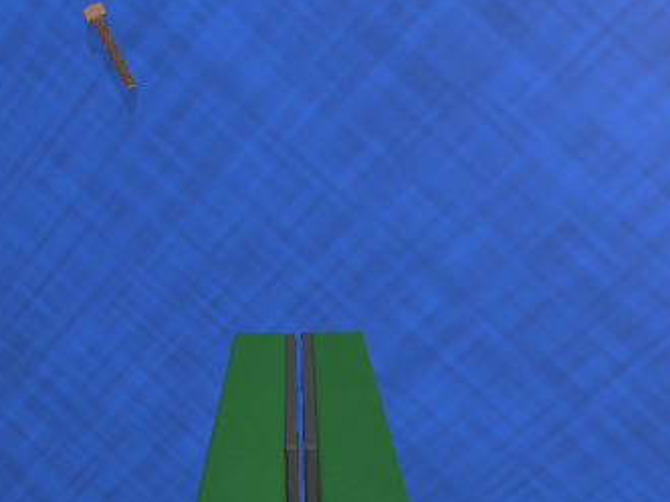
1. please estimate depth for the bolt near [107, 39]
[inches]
8.6 in
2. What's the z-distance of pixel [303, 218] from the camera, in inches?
9.2 in
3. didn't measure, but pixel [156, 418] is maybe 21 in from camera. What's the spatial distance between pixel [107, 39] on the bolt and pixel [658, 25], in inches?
6.4 in
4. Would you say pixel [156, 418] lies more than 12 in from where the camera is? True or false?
false
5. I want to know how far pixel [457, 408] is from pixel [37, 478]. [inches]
6.5 in
